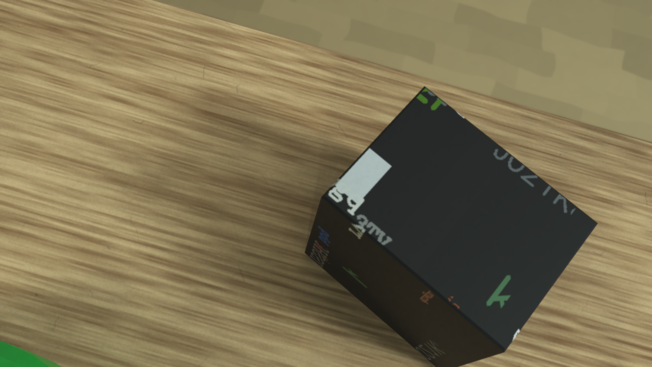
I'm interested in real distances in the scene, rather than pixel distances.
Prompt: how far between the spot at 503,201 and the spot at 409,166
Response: 31 mm

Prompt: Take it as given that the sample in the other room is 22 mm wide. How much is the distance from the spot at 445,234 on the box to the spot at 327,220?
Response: 38 mm

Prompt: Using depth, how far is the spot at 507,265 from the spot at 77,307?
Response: 156 mm

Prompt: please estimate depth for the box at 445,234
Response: 200 mm

